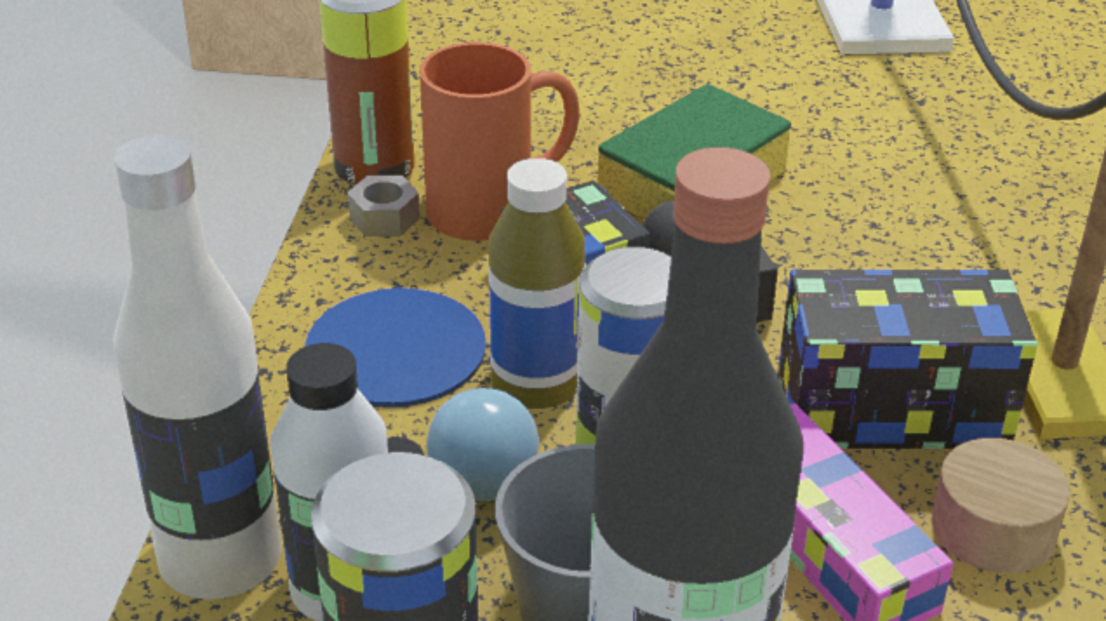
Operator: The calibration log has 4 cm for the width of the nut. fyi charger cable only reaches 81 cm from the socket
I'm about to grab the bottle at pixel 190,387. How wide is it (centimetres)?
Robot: 5 cm.
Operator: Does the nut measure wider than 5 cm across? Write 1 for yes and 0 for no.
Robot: 0
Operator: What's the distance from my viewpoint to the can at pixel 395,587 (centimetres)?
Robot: 58 cm.
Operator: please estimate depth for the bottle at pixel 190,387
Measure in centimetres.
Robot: 63 cm.
